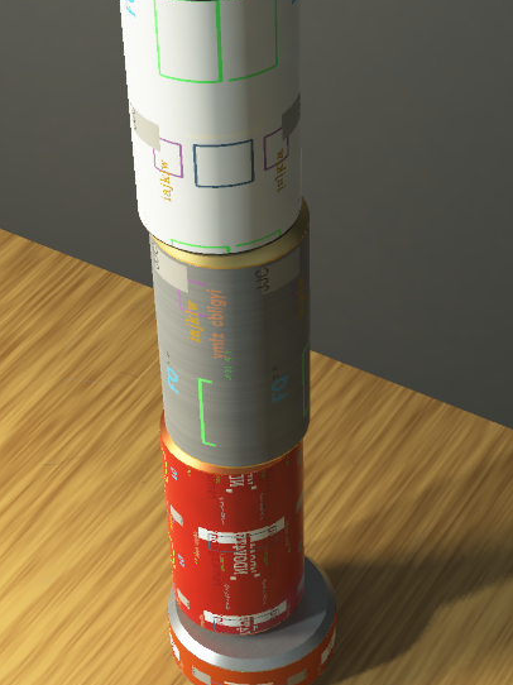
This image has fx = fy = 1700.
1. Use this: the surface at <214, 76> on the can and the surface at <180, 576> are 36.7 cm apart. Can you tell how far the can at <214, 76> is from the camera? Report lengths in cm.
74.1 cm
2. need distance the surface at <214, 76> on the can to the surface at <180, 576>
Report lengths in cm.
36.7 cm
